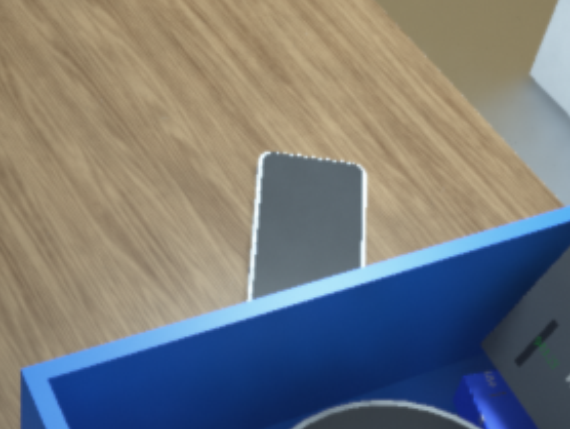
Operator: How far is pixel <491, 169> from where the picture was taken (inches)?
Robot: 36.1
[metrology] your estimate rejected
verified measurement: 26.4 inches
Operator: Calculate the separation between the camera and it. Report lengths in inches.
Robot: 26.4
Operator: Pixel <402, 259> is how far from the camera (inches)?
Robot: 20
